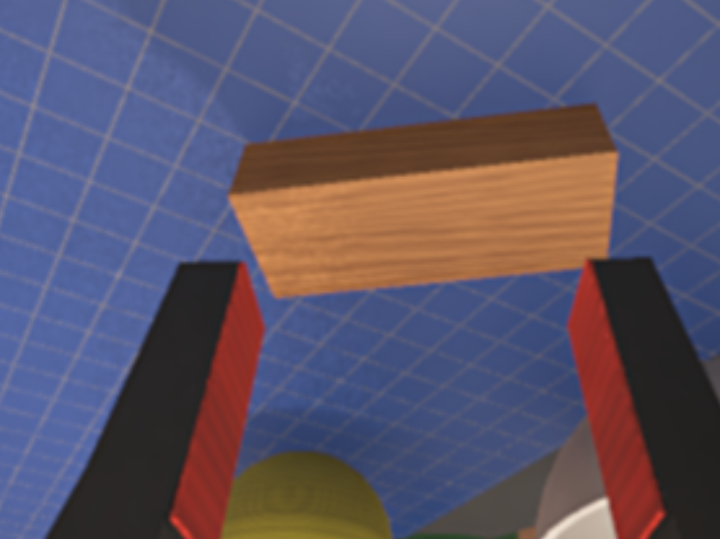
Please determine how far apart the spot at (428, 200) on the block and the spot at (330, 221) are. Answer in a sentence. The distance is about 2.1cm.
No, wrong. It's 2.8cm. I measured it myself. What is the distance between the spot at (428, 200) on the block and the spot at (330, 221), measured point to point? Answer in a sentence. It's 2.8cm.
